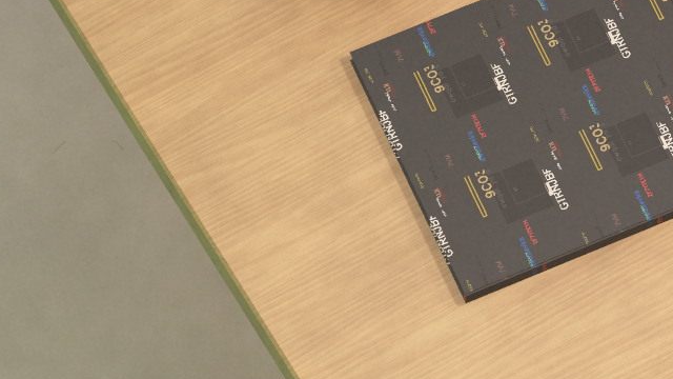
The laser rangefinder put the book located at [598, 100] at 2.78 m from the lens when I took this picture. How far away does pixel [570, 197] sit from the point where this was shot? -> 2.76 m
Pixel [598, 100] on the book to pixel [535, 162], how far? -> 0.05 m
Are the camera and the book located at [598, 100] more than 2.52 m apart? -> Yes
